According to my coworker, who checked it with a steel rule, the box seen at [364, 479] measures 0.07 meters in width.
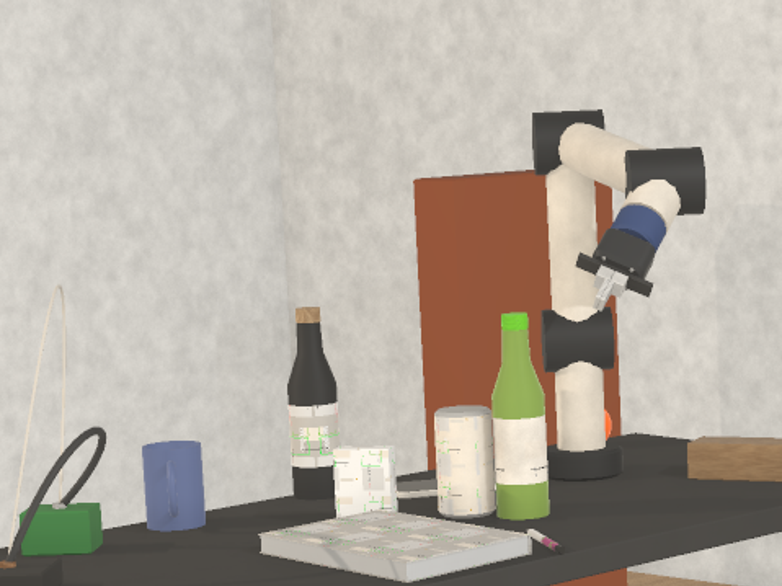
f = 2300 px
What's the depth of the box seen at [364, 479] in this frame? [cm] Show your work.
True size ≈ 7.0 cm (your figure)
Endpoints: (335, 481), (396, 478)
Size in the image = √((396 - 335)² + (481 - 478)²) = 61 px
Distance = focal length × true size / size in the image = 2300 × 7.0 / 61 = 263.9 cm
